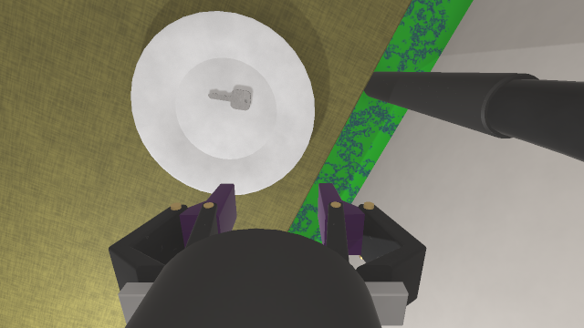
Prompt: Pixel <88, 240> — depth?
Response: 45.6 cm

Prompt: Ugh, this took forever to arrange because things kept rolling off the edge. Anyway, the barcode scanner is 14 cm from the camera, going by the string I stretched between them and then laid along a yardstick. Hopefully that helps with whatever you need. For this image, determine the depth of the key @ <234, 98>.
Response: 38 cm

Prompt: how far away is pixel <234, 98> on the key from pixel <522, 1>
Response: 77.4 cm

